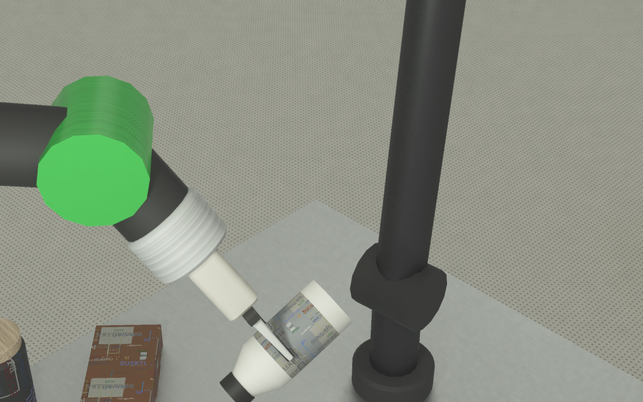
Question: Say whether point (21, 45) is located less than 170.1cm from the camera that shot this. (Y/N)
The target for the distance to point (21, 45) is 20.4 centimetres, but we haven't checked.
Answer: N

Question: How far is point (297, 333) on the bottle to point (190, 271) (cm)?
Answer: 10.8cm

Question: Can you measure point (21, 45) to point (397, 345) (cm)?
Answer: 305.1cm

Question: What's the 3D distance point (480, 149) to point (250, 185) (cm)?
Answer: 74.4cm

